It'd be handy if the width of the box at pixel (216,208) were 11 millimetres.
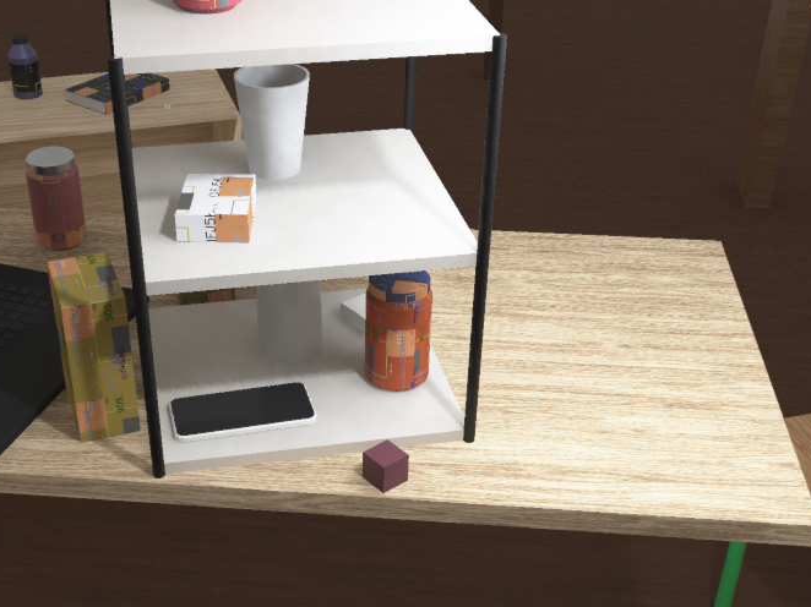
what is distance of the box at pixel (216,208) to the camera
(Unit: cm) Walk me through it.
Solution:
Actual span ≈ 7.3 cm
Endpoints: (177, 208), (254, 208)
Span in pixels = 254 - 177 = 77 px
Focal length ≈ 1190 px
Distance from the camera = focal length × actual span / span in pixels = 1190 × 7.3 / 77 = 112.8 cm
